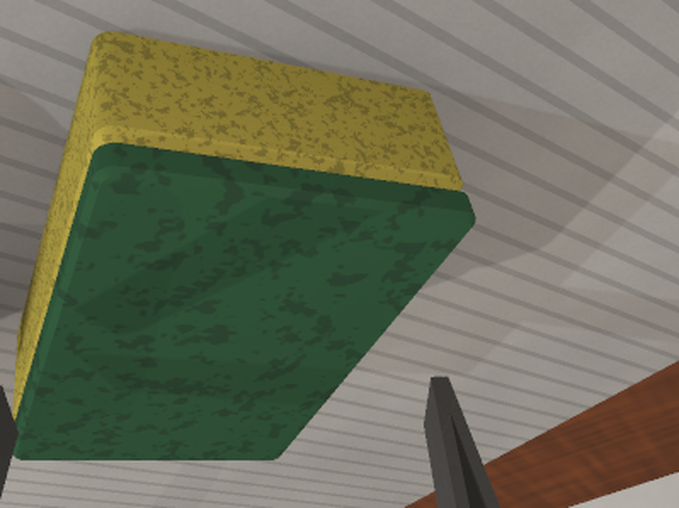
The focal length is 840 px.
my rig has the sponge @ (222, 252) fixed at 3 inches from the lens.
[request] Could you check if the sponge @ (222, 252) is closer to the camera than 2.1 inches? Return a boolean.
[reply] False
